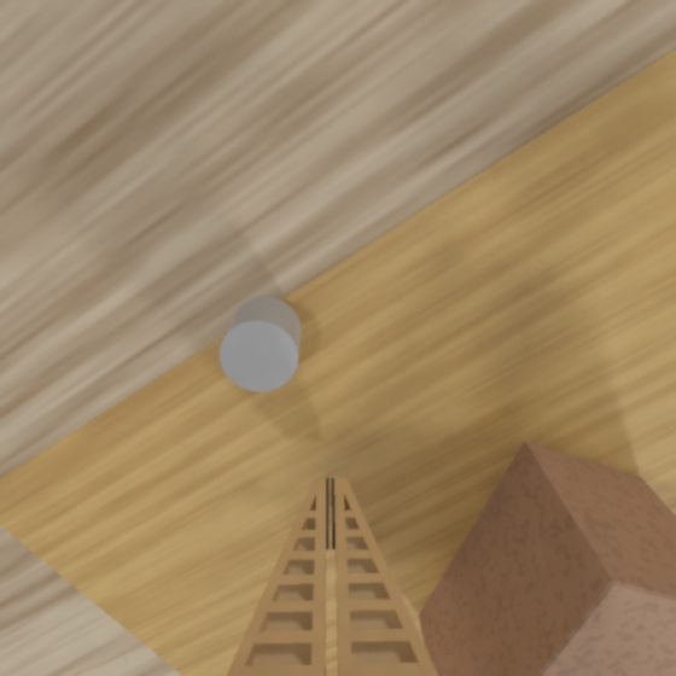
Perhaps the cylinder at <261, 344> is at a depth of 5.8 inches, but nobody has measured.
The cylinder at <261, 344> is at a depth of 5.7 inches.
